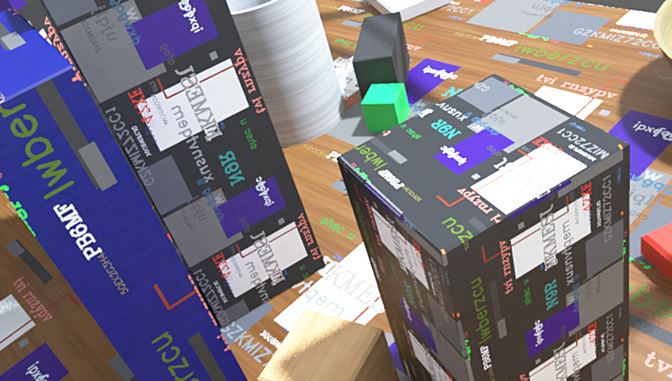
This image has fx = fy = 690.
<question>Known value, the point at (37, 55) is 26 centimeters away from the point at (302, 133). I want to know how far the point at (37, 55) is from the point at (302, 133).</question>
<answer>26 centimeters</answer>
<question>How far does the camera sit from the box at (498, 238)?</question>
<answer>approximately 20.1 centimeters</answer>
